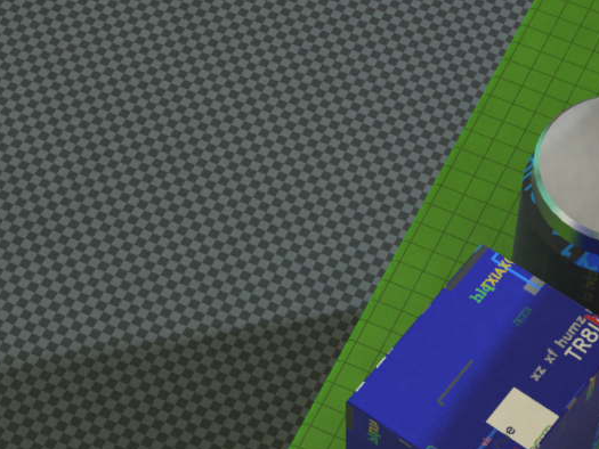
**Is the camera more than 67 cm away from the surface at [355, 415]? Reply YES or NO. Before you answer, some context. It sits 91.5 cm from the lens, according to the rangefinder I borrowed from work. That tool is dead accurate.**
YES

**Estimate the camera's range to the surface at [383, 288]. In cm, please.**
118.3

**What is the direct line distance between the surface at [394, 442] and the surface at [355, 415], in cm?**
2.3

